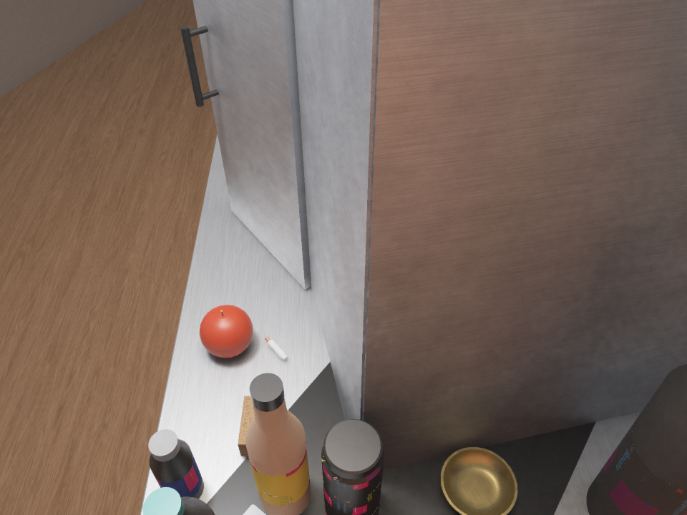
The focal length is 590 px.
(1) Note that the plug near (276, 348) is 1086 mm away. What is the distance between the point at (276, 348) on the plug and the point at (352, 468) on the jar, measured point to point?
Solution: 392 mm
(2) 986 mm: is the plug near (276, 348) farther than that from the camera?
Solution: yes
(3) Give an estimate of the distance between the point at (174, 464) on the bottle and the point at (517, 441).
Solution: It comes to 543 mm.
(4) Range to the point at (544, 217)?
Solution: 595 mm.
